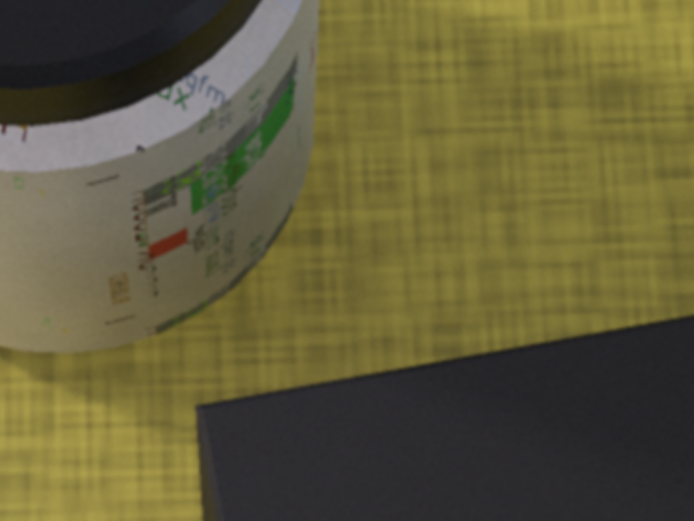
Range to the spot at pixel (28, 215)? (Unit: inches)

15

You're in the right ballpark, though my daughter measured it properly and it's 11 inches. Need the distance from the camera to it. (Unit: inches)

11

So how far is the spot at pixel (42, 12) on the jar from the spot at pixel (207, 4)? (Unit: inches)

0.5

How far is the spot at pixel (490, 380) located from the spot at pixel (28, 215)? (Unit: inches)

1.7

